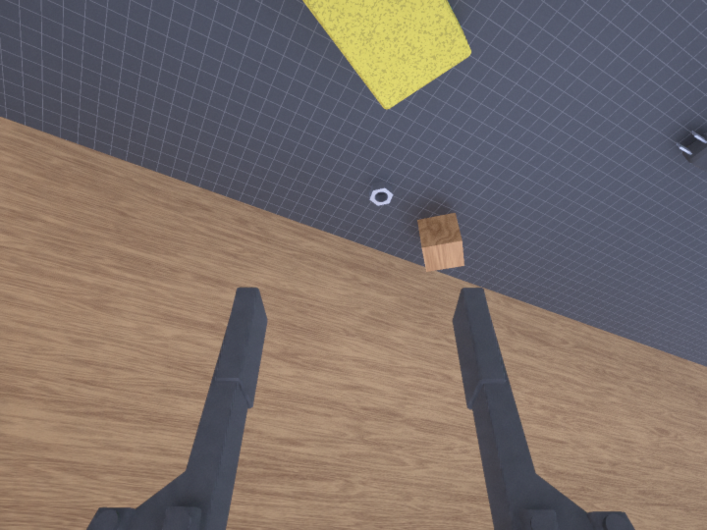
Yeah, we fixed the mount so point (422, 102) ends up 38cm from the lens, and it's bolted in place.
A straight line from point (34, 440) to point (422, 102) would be 59.5cm long.
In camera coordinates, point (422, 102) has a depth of 38cm.
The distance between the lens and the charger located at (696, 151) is 40.8cm.
